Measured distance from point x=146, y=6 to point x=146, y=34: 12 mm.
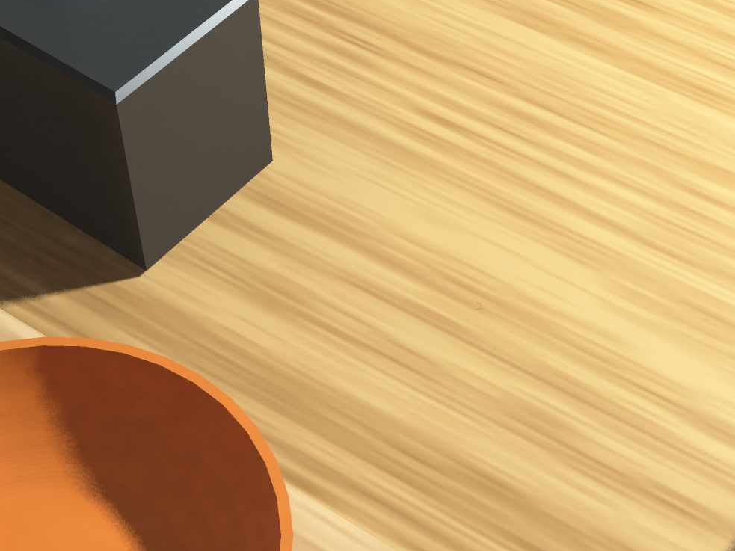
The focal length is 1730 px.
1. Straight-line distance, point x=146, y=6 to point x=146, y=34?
12 mm
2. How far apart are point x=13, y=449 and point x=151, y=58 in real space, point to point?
111 mm
